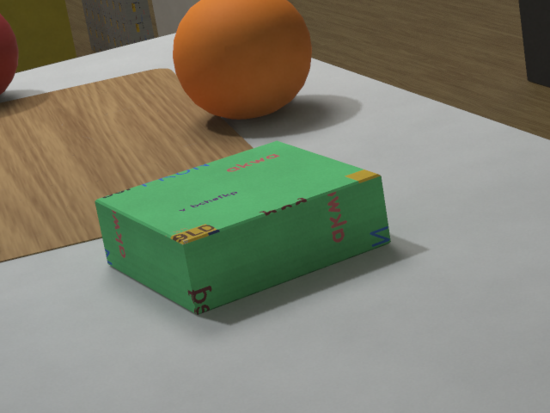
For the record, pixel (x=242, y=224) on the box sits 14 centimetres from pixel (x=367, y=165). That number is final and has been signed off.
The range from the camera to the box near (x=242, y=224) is 54 centimetres.
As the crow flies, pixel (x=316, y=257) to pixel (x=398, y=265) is 3 centimetres.
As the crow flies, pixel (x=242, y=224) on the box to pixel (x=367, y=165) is 14 centimetres.
